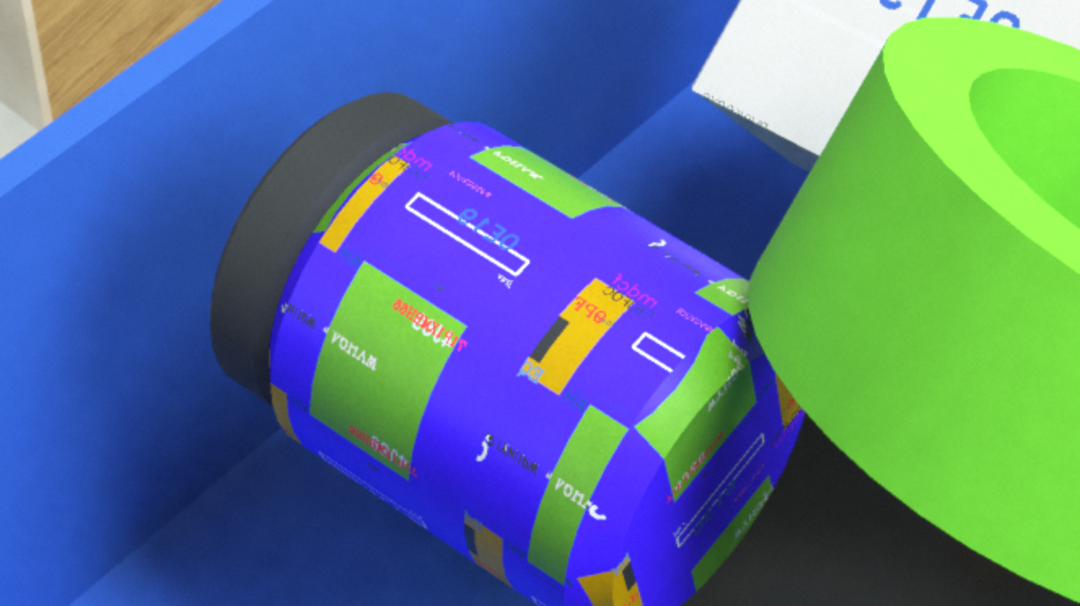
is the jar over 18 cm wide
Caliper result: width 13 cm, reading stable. No.
